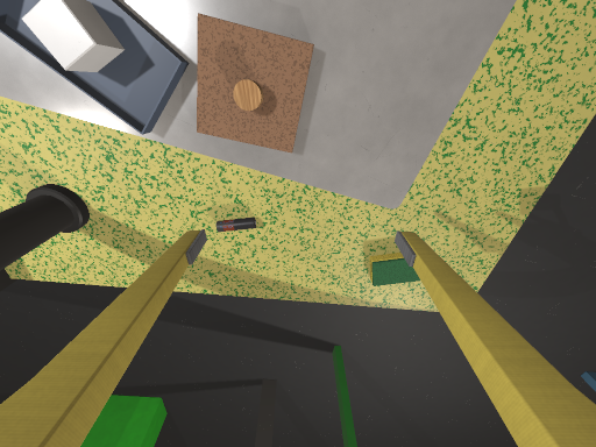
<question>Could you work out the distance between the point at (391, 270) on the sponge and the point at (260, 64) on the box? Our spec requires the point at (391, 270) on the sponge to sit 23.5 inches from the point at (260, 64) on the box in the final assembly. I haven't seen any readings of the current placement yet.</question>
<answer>16.5 inches</answer>
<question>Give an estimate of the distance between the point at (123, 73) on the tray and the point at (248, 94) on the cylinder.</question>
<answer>7.3 inches</answer>
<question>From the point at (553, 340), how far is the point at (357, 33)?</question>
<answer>95.1 inches</answer>
